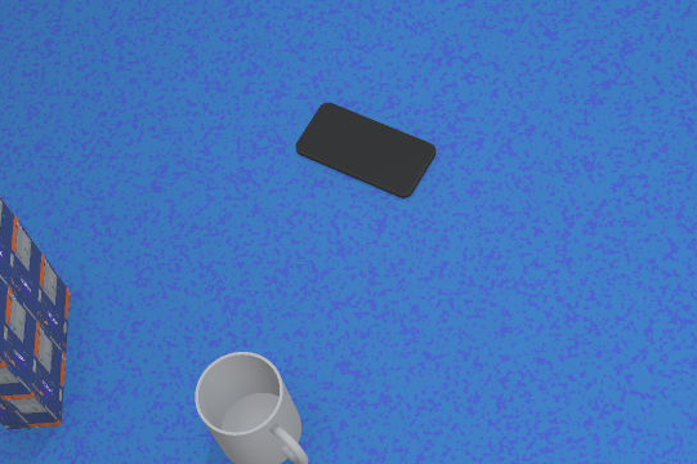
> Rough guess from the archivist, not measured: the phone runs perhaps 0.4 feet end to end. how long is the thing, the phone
0.5 feet.
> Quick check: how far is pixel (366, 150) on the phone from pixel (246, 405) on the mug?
1 foot.
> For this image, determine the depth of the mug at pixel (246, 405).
4.5 feet.
